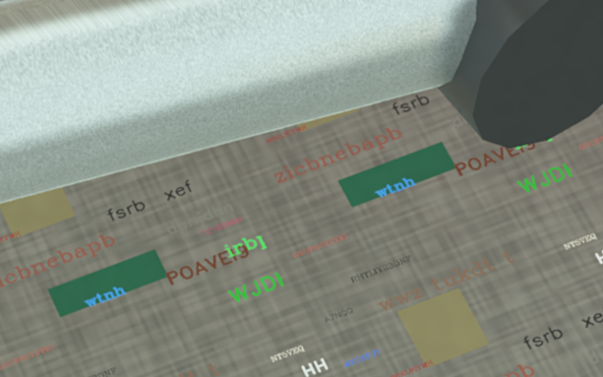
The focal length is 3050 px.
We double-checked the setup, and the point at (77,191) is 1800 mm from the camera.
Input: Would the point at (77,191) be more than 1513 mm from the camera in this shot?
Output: Yes
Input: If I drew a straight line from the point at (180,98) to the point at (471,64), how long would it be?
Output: I get 74 mm.
